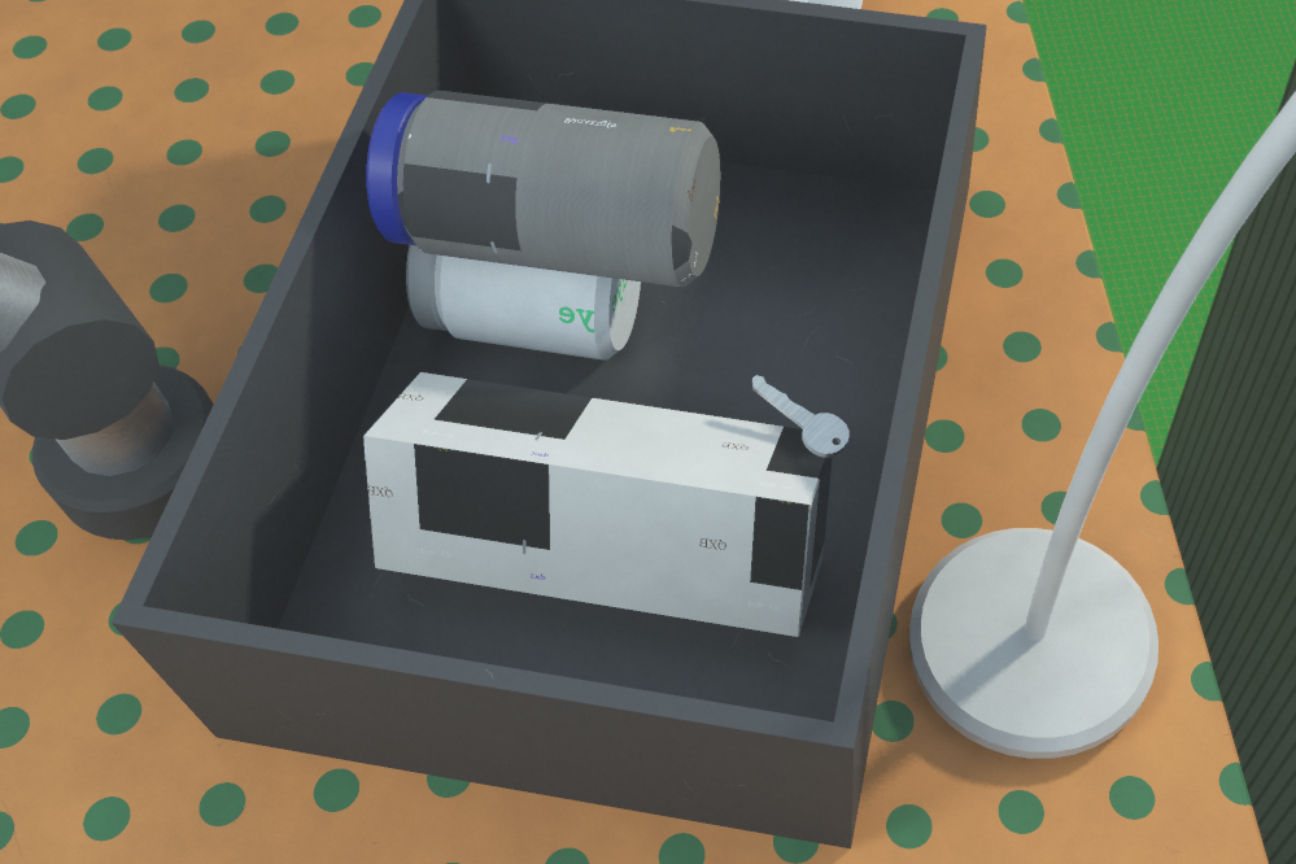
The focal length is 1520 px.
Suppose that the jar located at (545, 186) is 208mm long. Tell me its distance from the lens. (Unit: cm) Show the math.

Real size = 20.8 cm (your figure)
Edges: (367, 164), (718, 207)
Size in the image = sqrt((718 - 367)**2 + (207 - 164)**2) = 354 px
Distance = focal length * real size / size in the image = 1520 * 20.8 / 354 = 89.3 cm
